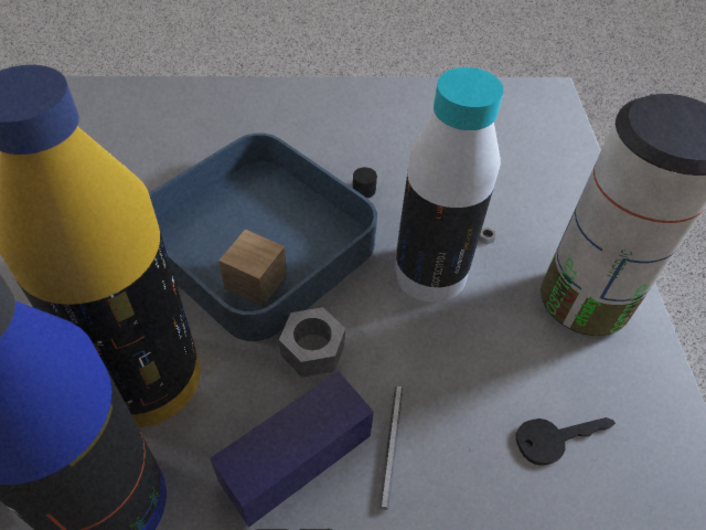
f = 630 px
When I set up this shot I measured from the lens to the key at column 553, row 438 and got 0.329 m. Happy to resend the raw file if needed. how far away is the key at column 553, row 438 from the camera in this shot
0.329 m
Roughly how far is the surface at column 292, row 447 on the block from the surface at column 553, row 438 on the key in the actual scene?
Approximately 0.135 m
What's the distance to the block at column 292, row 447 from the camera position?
Approximately 0.293 m
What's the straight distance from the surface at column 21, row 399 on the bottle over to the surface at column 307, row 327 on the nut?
Approximately 0.188 m
